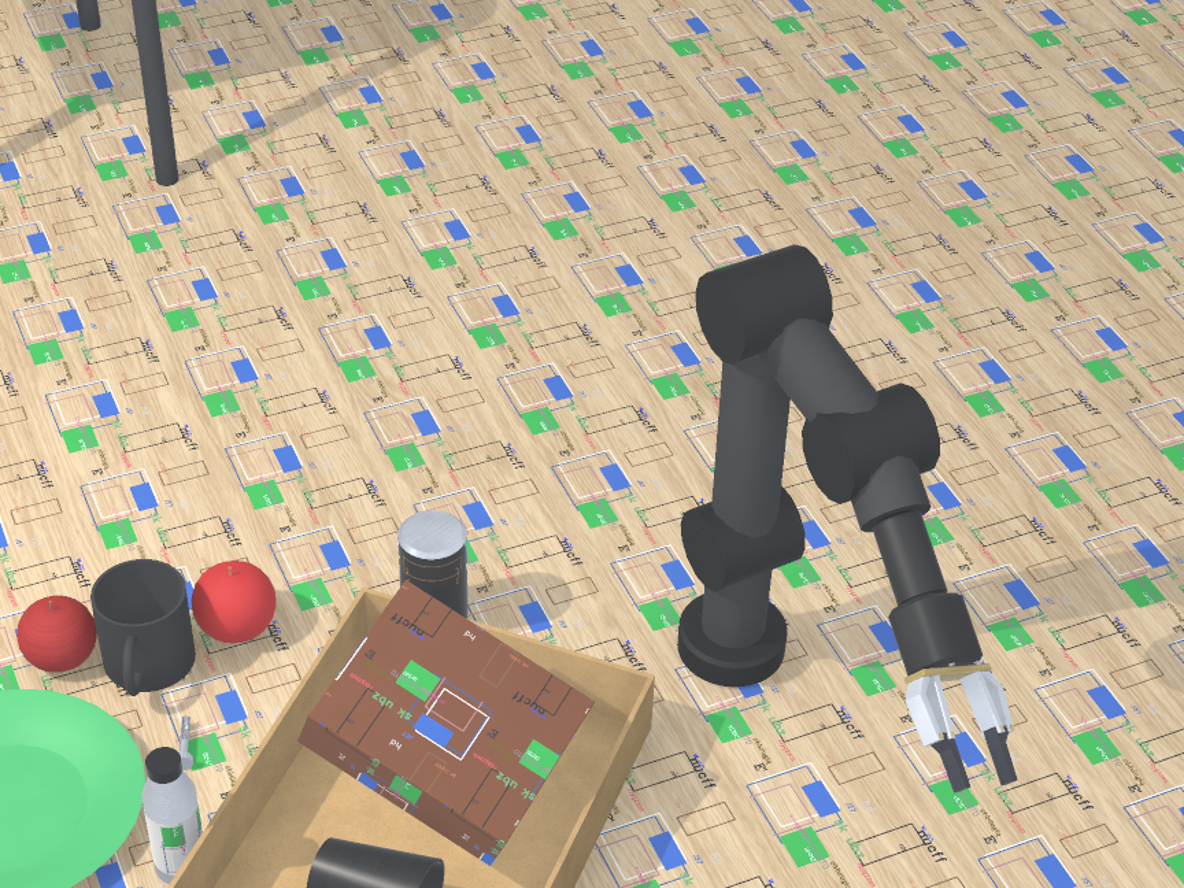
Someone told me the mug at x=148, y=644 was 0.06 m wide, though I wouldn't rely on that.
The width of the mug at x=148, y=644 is 0.09 m.
